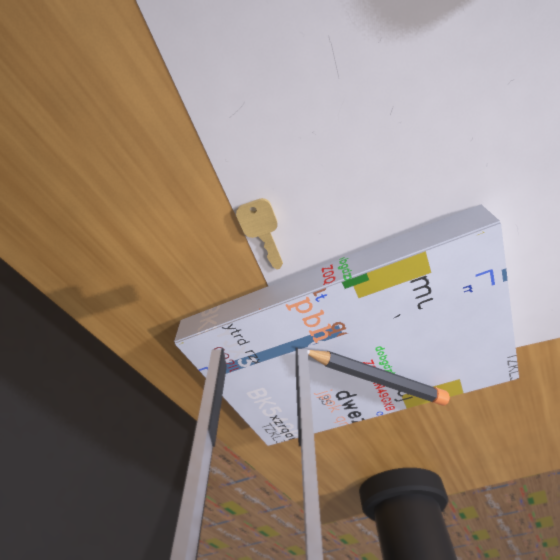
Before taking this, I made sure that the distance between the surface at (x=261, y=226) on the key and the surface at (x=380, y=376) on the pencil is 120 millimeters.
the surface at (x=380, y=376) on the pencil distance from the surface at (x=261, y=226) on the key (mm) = 120
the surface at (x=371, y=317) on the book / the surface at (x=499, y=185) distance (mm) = 95
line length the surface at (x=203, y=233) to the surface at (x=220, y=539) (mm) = 2489
